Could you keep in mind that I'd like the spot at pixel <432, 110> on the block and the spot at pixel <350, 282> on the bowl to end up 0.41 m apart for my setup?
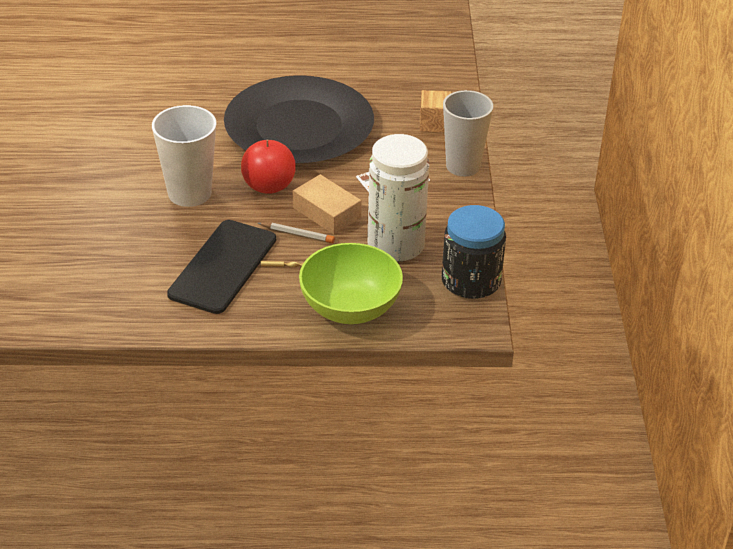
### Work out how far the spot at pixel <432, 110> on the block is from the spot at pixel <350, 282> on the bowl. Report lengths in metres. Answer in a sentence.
Measured in 3D, the distance from the spot at pixel <432, 110> on the block to the spot at pixel <350, 282> on the bowl is 0.34 m.

